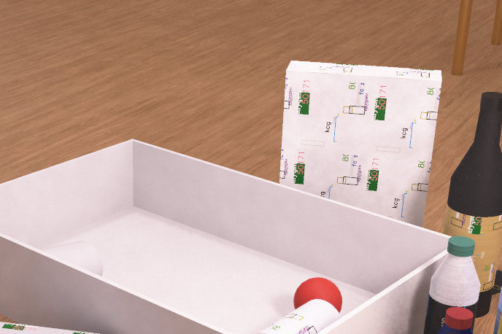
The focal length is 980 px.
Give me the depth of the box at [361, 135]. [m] 1.4 meters
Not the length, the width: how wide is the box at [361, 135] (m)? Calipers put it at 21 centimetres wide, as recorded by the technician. 0.21 meters
